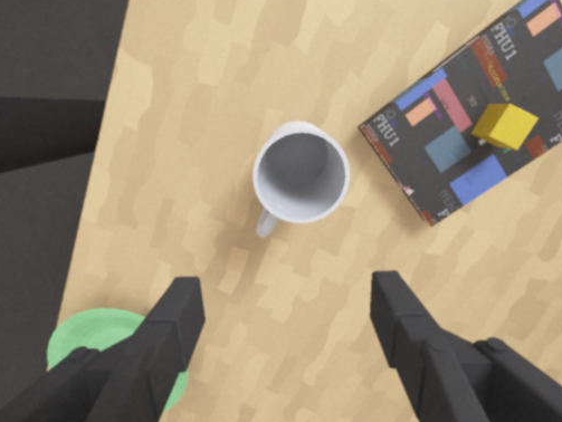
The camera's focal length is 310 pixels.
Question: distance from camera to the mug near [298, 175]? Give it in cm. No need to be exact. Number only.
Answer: 33

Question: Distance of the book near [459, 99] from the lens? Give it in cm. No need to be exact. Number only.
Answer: 29

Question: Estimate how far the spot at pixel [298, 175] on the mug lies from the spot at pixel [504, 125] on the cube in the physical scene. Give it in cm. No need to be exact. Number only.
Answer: 19

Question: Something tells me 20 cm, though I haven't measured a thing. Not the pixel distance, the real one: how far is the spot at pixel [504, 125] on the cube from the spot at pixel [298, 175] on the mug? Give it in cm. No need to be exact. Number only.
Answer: 19

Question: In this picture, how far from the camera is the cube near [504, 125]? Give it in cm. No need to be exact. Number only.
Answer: 27

